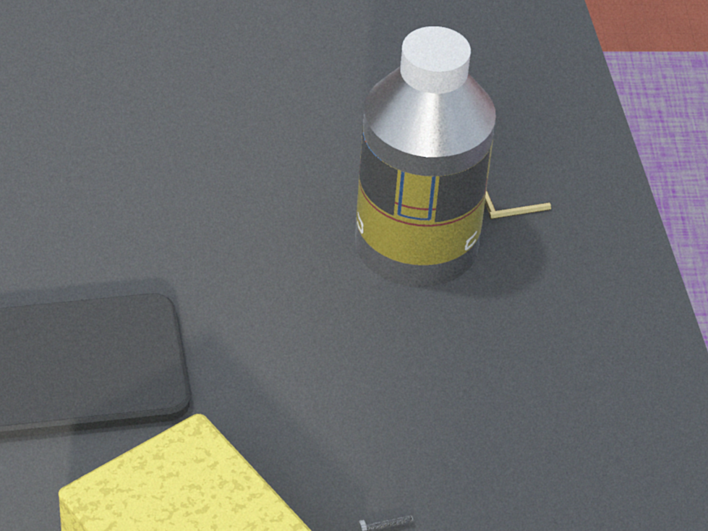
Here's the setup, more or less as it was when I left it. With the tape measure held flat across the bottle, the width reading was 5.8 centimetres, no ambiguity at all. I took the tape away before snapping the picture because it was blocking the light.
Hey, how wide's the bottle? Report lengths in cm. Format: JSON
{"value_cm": 5.8}
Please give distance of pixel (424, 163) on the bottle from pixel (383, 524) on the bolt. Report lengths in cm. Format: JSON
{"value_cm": 16.1}
